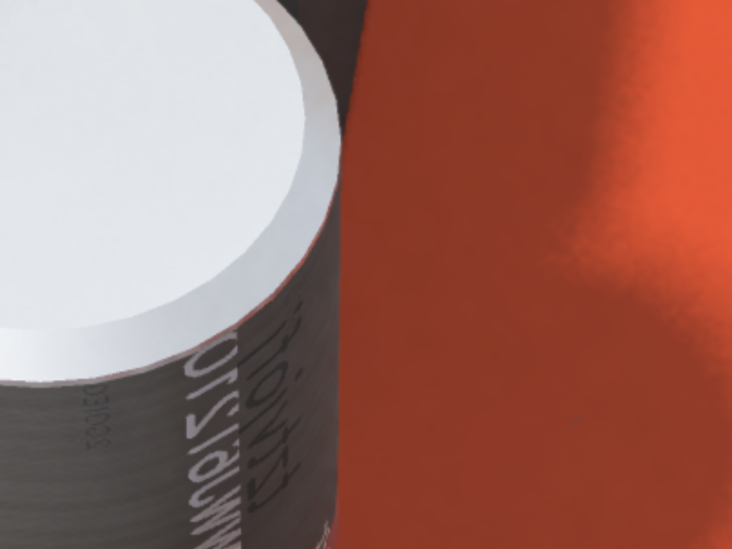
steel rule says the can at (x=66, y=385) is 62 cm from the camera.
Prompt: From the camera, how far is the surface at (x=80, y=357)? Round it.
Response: 62 cm

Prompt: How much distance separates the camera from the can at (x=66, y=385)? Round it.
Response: 62 cm

